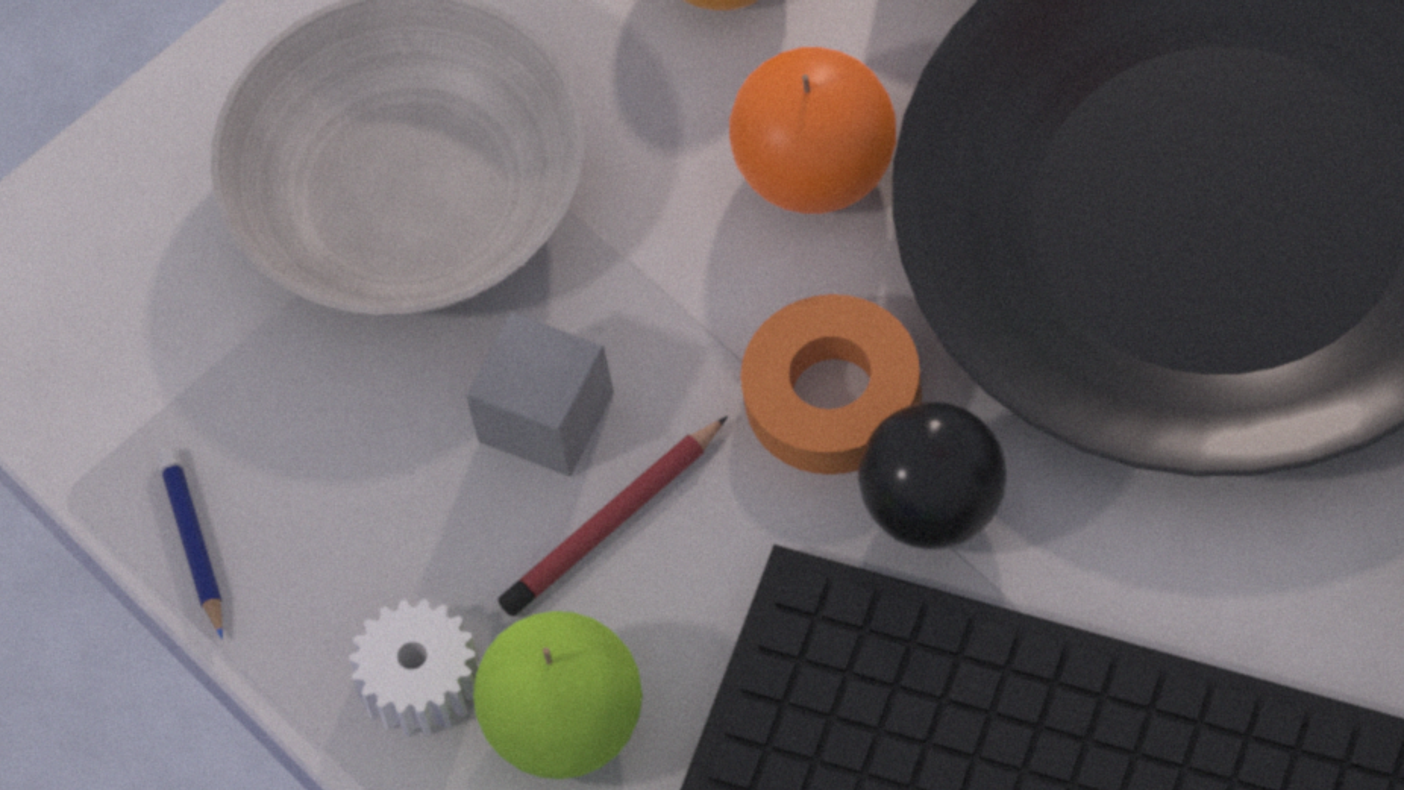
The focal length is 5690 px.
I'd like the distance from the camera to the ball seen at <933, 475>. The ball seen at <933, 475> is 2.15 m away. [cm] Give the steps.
Distance from the camera = 215.0 cm (from the question)
There's nothing to calculate: the depth is 215.0 cm.
